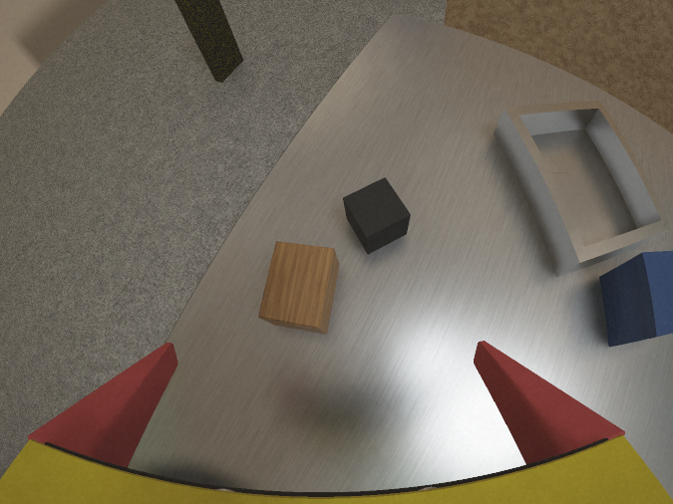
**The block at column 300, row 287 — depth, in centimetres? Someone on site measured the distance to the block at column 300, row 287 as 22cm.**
22 cm.

